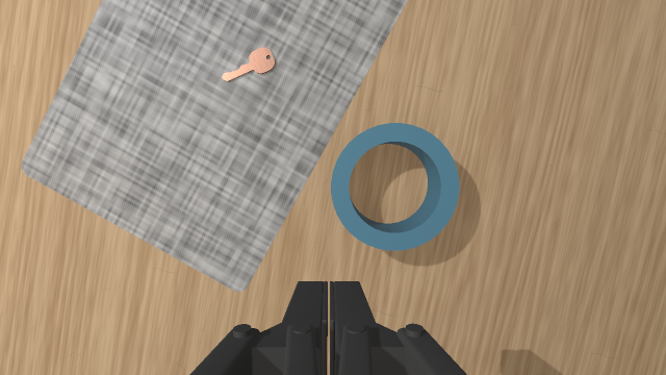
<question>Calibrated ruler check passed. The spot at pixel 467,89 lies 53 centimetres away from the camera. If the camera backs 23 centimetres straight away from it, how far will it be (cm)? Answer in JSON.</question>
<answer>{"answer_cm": 76}</answer>
